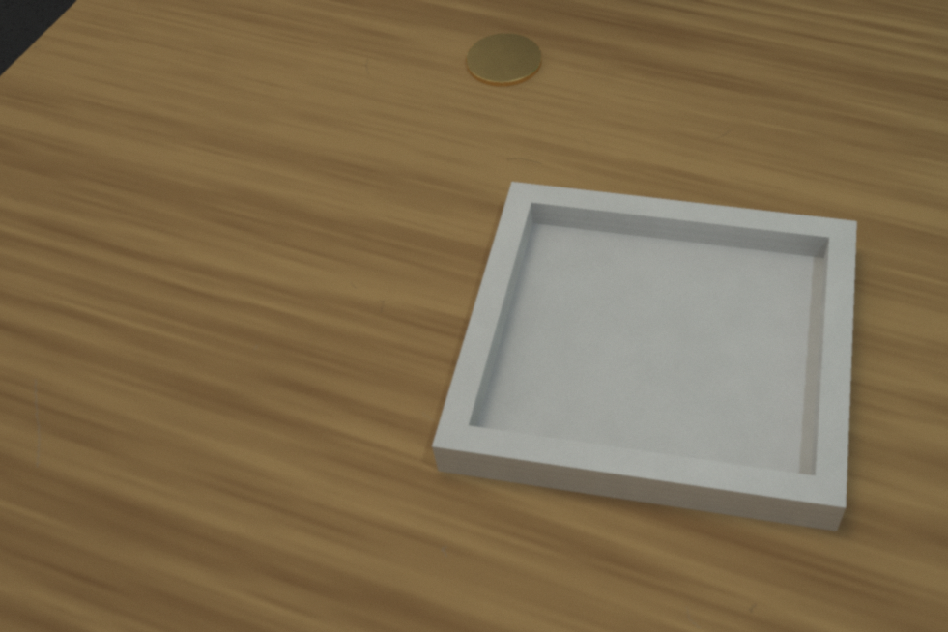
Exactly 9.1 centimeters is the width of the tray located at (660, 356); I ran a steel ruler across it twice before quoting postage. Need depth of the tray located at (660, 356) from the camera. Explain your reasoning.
Actual span = 9.1 cm (given)
Opposite edges: (471, 319), (849, 376)
Span in pixels = sqrt((849 - 471)^2 + (376 - 319)^2) = 382 px
Focal length ≈ 1080 px
Depth = focal length * actual span / span in pixels = 1080 * 9.1 / 382 = 25.7 cm
